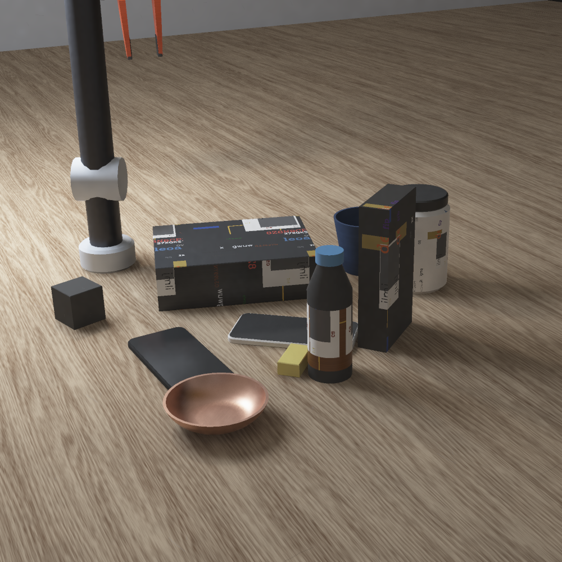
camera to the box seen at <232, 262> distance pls 118.6 centimeters.
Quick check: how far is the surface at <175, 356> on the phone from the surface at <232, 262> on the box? 17.4 centimeters.
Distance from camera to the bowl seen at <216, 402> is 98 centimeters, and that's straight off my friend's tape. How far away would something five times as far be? 490 centimeters.
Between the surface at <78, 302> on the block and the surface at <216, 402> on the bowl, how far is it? 27 centimeters.
